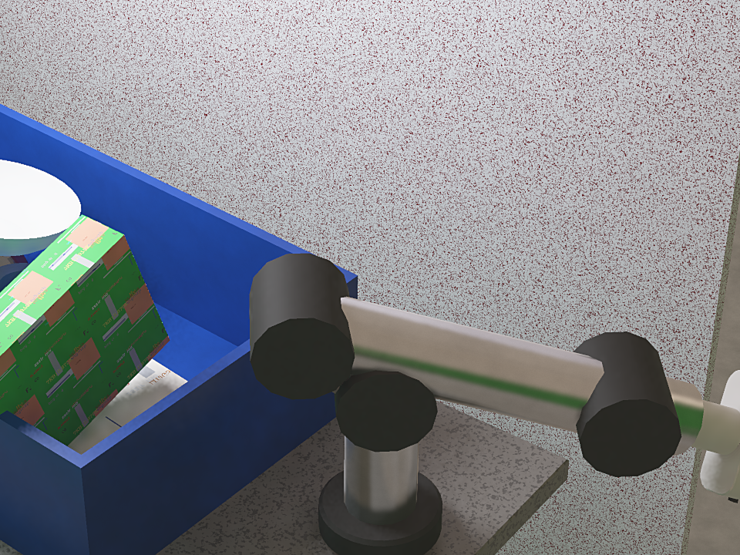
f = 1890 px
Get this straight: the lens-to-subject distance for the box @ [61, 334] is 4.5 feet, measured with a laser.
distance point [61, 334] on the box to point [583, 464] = 2.2 feet
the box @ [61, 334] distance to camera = 4.5 feet
